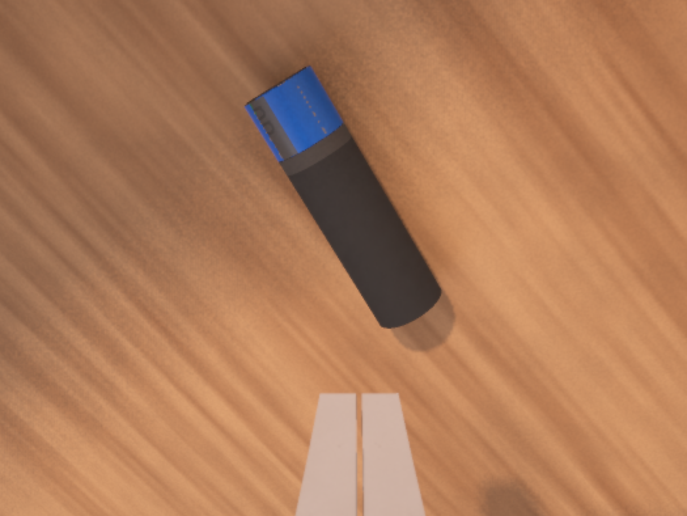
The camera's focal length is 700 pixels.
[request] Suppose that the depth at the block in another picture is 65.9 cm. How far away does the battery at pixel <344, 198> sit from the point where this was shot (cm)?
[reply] Somewhere near 16.3 cm.
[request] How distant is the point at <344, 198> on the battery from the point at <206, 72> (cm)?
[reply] Somewhere around 4.9 cm.
